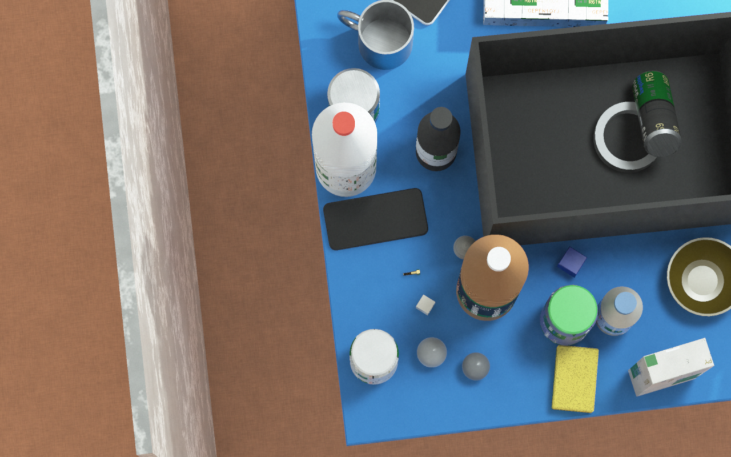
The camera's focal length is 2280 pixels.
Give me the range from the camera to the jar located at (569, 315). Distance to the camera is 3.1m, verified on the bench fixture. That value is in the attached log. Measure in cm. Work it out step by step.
Distance = 310.0 cm (given)
Answer: 310.0 cm
